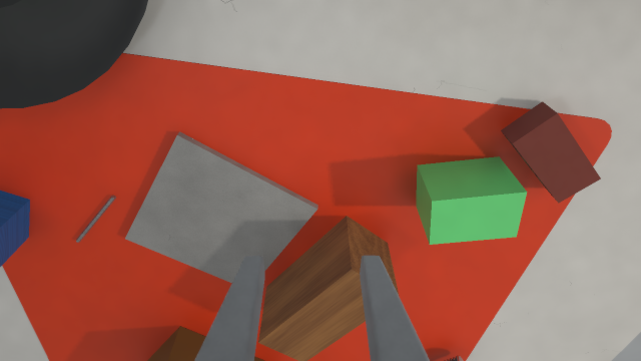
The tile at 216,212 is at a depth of 0.257 m.
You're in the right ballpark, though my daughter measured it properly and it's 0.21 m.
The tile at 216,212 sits 0.21 m from the camera.
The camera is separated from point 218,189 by 0.201 m.
